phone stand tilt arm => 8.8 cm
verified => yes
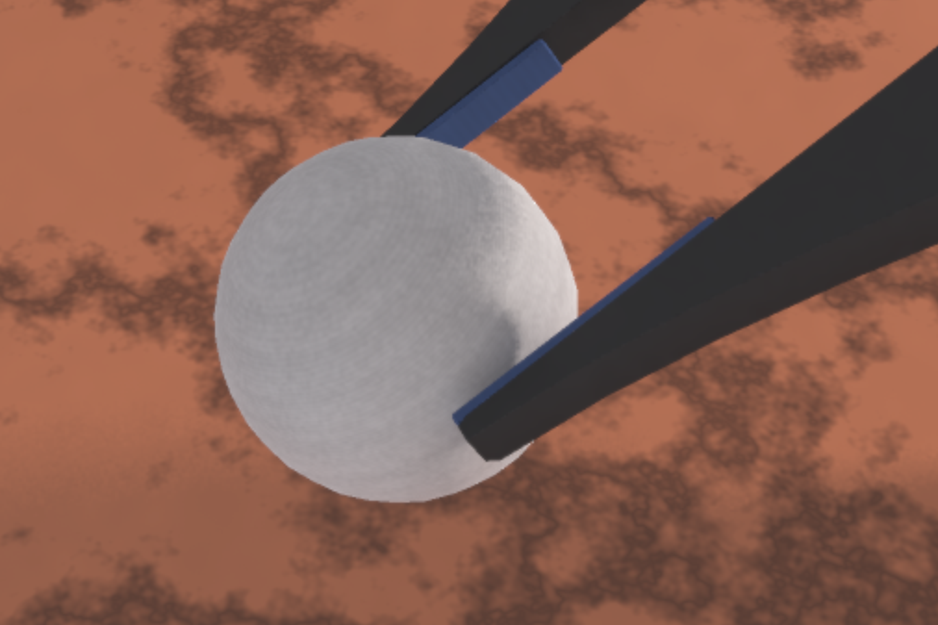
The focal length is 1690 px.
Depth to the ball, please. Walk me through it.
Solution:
Real size ≈ 3.3 cm
Endpoints: (225, 256), (515, 363)
Size in the image = sqrt((515 - 225)^2 + (363 - 256)^2) = 309 px
Depth = focal length * real size / size in the image = 1690 * 3.3 / 309 = 18.0 cm
